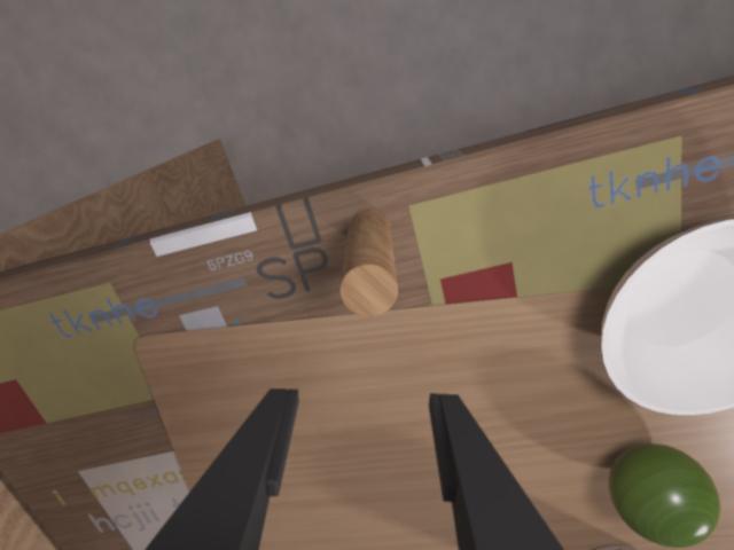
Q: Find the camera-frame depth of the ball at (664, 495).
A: 29.9 cm
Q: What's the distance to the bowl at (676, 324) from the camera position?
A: 30.4 cm
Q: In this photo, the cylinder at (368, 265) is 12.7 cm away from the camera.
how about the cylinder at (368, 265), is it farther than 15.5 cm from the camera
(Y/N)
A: N
